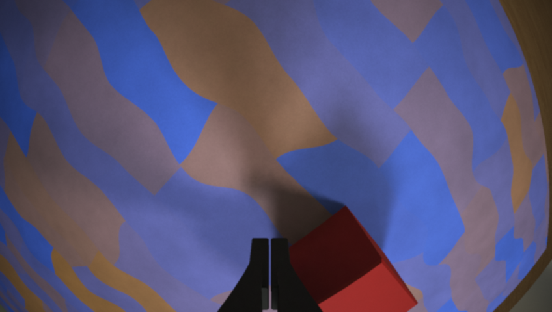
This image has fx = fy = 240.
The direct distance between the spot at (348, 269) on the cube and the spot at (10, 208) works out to 279 millimeters.
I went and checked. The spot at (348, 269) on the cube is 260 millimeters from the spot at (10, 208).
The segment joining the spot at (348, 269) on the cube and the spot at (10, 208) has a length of 260 millimeters.
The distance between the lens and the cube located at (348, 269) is 83 millimeters.
